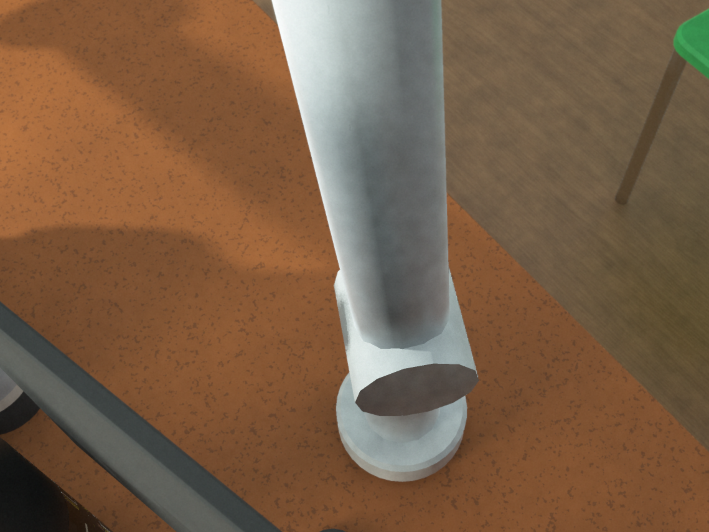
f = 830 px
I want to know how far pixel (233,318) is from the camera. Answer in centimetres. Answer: 78.9 cm
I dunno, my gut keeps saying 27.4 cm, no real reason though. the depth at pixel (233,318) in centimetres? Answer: 78.9 cm
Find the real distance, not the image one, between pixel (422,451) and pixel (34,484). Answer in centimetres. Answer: 30.9 cm
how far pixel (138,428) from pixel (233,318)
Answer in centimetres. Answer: 52.9 cm
